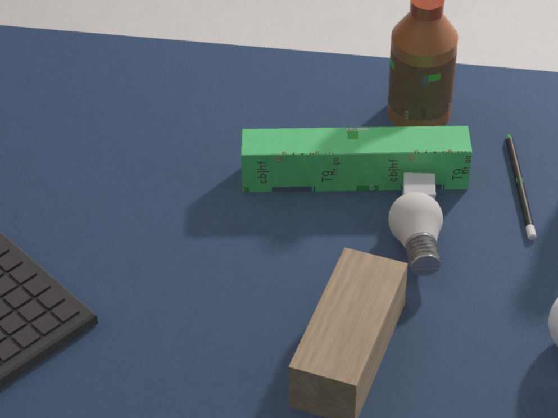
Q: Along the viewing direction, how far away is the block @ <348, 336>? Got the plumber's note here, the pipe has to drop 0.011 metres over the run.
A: 1.017 metres
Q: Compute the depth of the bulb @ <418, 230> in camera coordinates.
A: 1.112 metres
